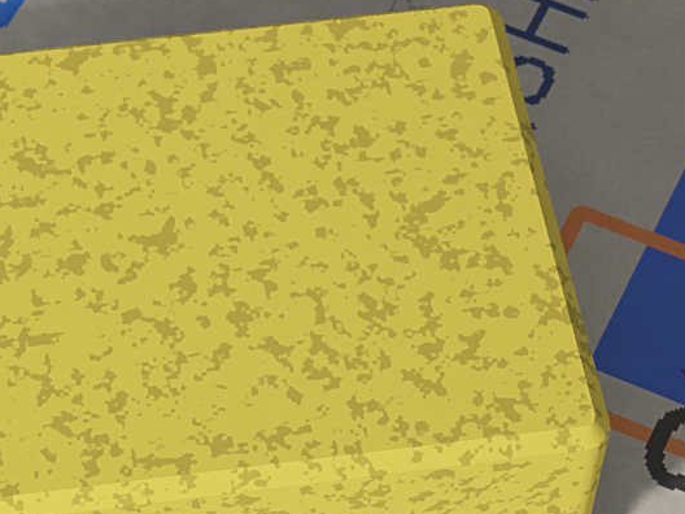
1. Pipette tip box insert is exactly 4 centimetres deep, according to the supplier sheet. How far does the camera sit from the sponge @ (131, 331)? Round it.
approx. 38 centimetres
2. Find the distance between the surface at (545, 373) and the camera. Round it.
approx. 38 centimetres
